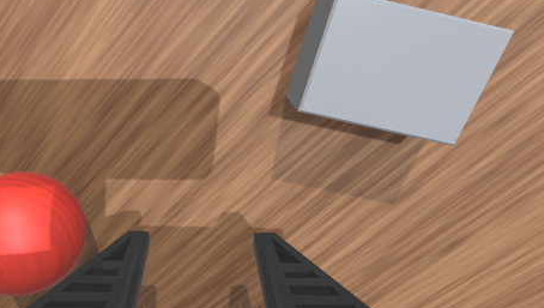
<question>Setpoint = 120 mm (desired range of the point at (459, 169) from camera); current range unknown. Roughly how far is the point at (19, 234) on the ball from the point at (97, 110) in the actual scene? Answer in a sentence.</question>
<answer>Taking depth into account, the point at (19, 234) on the ball and the point at (97, 110) are 46 mm apart.</answer>
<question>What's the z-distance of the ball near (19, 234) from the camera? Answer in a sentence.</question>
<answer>The range from the camera to the ball near (19, 234) is 93 mm.</answer>
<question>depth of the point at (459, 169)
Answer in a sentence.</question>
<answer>The camera sees the point at (459, 169) at a depth of 145 mm.</answer>
